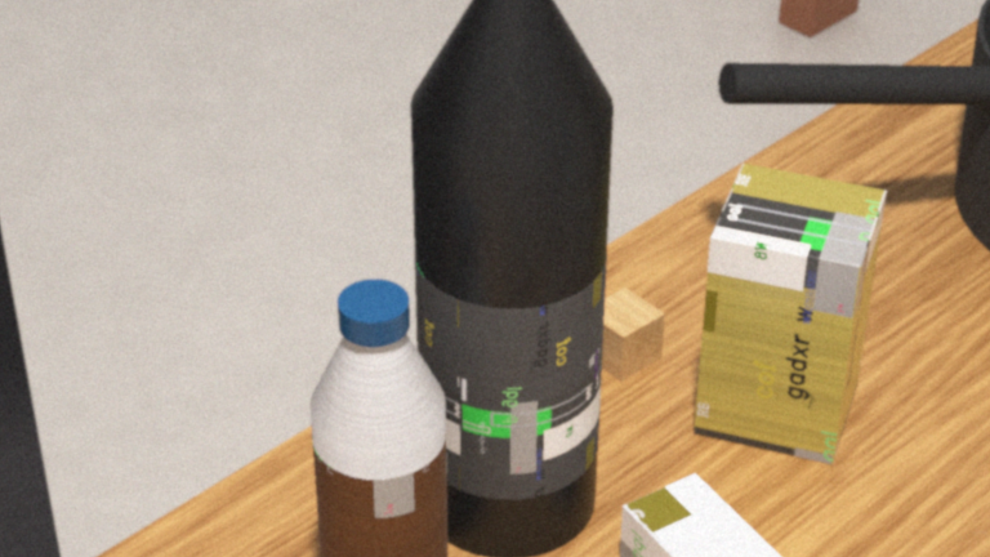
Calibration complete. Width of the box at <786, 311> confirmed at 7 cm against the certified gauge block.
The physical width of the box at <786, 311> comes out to 7 cm.
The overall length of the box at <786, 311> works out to 13 cm.
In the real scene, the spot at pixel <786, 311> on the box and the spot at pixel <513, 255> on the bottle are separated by 16 cm, point to point.
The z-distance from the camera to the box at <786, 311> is 89 cm.
